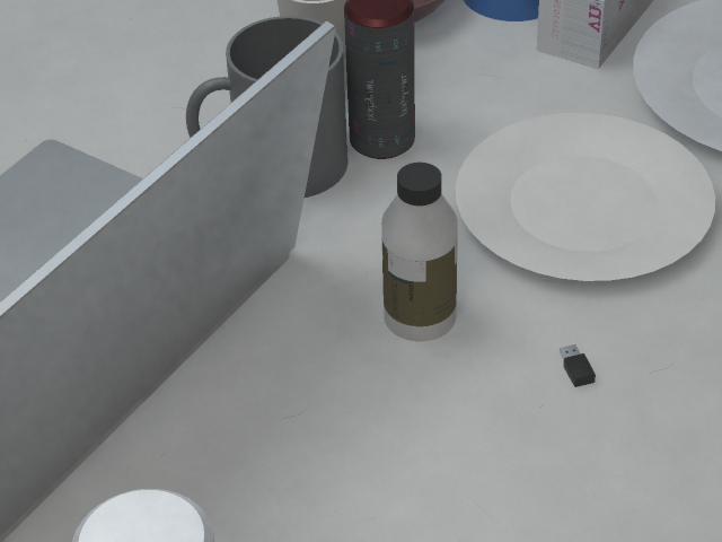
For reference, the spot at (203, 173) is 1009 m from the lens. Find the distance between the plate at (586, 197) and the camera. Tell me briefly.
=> The camera is 1273 millimeters from the plate at (586, 197).
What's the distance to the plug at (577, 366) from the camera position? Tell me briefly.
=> Its depth is about 1136 millimeters.
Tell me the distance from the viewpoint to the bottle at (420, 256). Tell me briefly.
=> Roughly 1115 millimeters.
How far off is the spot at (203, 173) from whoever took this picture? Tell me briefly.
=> It looks closer to 1009 millimeters, so I'd double-check that 1009 m.
